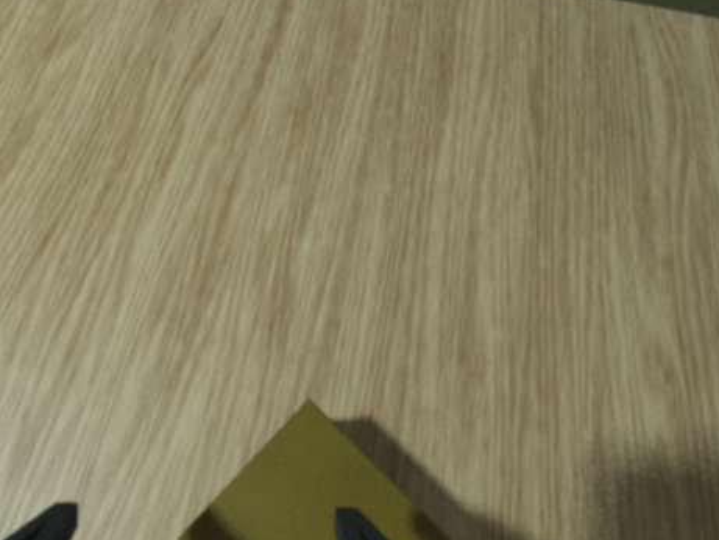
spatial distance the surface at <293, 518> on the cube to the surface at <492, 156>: 20.7 cm
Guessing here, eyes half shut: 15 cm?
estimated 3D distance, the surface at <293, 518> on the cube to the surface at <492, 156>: 20.7 cm
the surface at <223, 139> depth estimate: 27.5 cm
